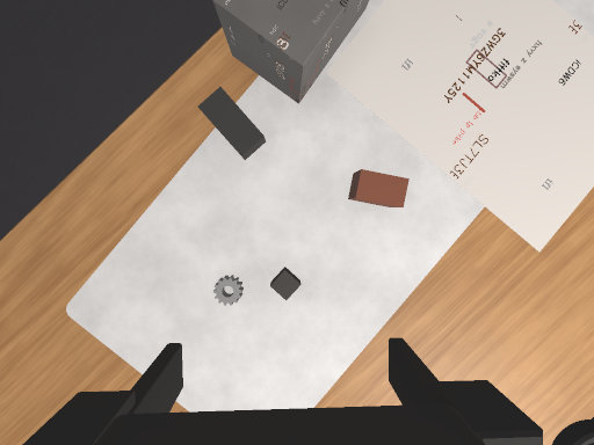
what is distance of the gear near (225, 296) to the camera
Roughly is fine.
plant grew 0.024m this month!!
0.36m
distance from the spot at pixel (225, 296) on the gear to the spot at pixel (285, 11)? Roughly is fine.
0.26m
